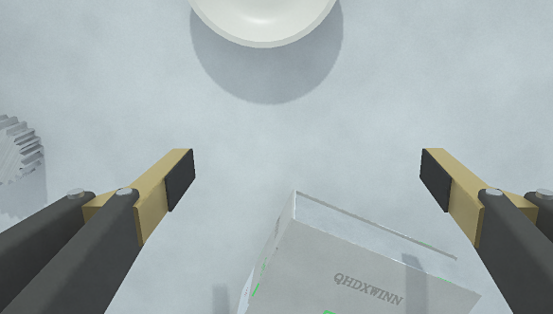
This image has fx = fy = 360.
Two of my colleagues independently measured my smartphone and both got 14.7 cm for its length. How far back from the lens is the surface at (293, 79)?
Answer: I'd estimate 19.7 cm.
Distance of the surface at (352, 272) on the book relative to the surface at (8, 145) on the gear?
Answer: My estimate is 20.4 cm.
